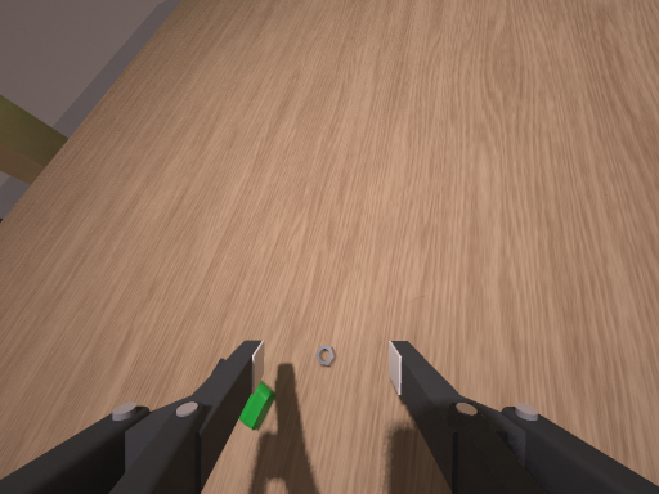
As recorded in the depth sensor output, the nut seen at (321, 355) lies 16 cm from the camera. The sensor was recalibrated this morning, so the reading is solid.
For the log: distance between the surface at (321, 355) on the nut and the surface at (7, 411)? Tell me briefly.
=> It comes to 34 cm.
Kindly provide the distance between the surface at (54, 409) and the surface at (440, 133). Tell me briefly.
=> 42 cm
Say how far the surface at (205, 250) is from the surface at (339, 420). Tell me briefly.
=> 19 cm
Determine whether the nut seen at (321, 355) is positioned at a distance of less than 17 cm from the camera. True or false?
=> True.
